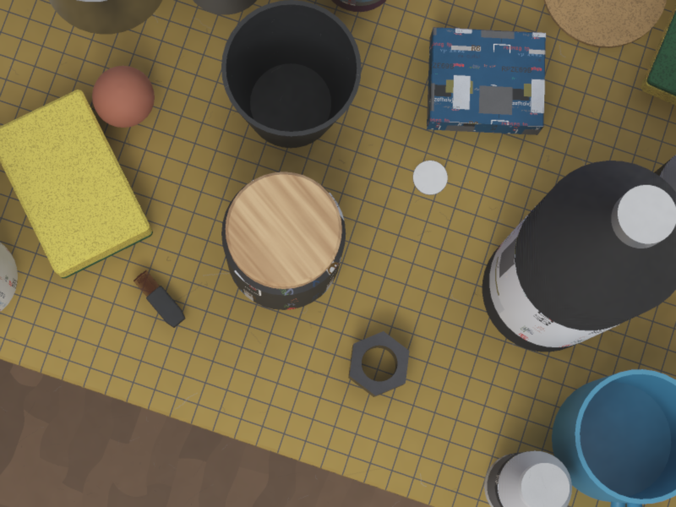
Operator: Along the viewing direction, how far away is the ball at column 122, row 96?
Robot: Its depth is about 105.4 cm.
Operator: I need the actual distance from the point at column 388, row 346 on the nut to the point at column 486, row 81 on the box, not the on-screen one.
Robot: Somewhere around 19.7 cm.
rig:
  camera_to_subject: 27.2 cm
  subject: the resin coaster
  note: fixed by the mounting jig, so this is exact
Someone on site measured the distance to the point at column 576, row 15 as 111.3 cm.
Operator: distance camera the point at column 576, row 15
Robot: The depth is 111.3 cm.
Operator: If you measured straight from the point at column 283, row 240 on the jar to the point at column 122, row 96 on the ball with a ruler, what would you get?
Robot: 17 cm
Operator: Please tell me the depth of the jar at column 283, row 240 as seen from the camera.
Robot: Depth: 97.2 cm.
